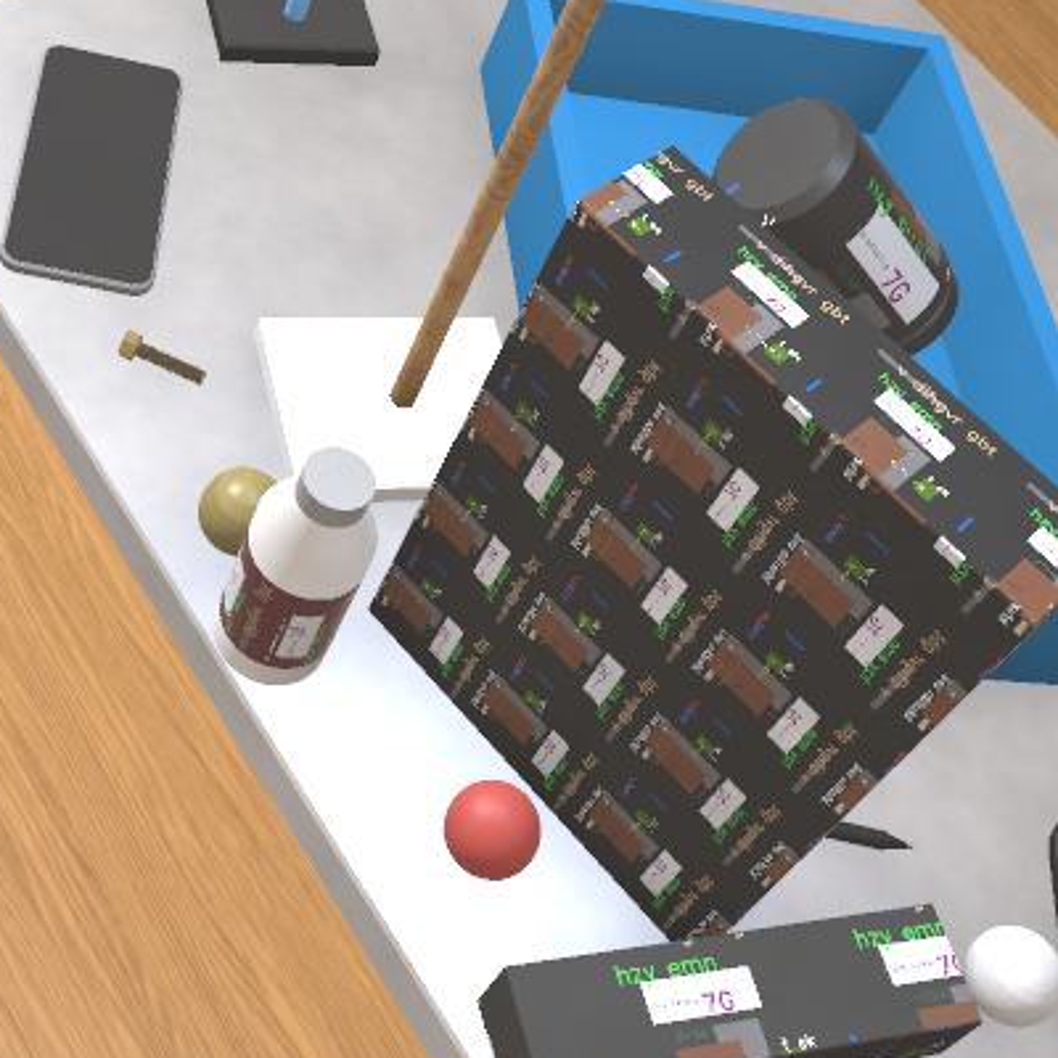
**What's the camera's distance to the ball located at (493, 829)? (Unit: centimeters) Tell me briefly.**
About 78.4 cm from the camera.

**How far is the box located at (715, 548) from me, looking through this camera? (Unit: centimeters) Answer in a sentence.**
The camera is 69.5 cm from the box located at (715, 548).

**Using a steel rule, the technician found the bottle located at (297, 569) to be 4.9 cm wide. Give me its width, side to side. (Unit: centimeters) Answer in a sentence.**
The answer is 4.9 cm.

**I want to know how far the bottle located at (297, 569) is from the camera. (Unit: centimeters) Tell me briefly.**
78.4 cm.

